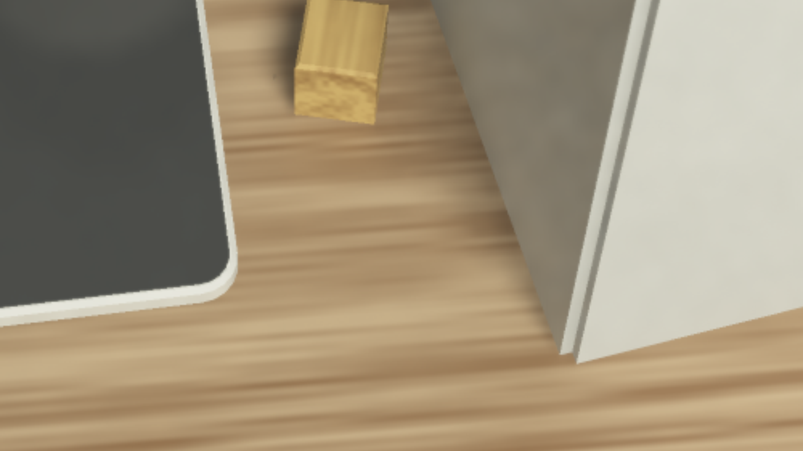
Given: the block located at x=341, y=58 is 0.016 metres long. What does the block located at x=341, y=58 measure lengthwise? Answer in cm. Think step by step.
True span = 1.6 cm (as stated)
Answer: 1.6 cm
